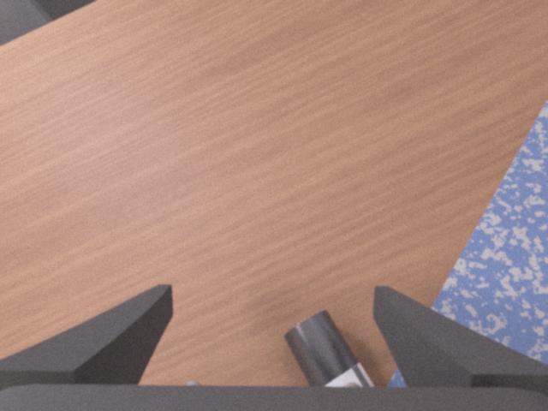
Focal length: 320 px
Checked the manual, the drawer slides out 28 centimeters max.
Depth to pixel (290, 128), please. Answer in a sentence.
Seen from the camera, pixel (290, 128) lies at a depth of 23.6 centimeters.
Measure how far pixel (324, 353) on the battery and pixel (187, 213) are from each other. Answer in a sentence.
The distance from pixel (324, 353) on the battery to pixel (187, 213) is 12.9 centimeters.
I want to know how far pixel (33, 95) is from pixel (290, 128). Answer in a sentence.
As the crow flies, pixel (33, 95) to pixel (290, 128) is 27 centimeters.
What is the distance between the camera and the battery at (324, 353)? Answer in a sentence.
Relative to the camera, the battery at (324, 353) sits at a depth of 14.4 centimeters.
